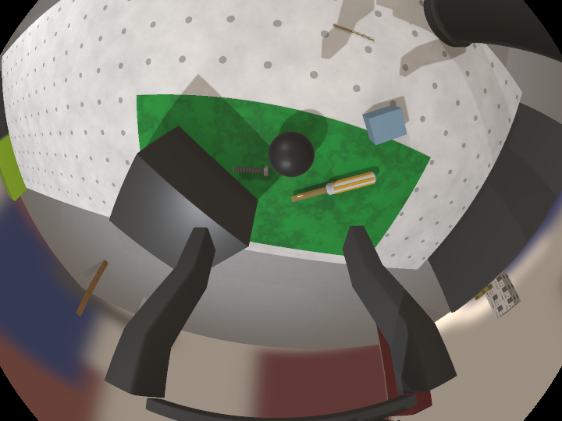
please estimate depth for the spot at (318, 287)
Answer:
1895 mm
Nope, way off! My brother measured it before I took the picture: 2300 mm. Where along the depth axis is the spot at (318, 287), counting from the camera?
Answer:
2300 mm
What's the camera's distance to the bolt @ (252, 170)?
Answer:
331 mm
